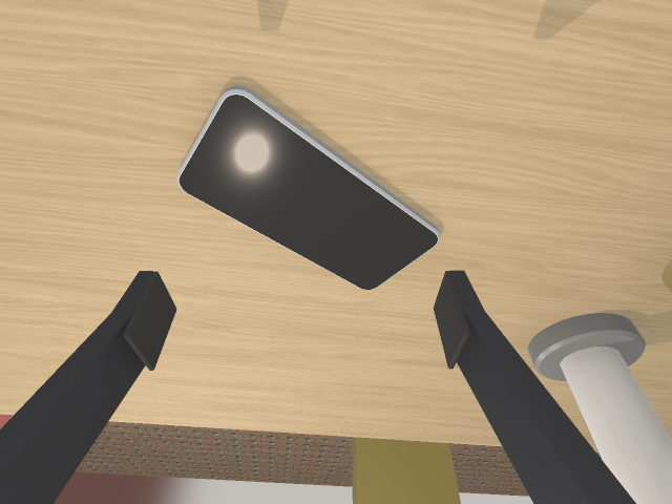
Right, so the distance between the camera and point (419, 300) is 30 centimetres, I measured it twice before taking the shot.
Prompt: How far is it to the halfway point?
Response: 15 centimetres

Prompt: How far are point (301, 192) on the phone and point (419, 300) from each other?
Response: 14.6 centimetres

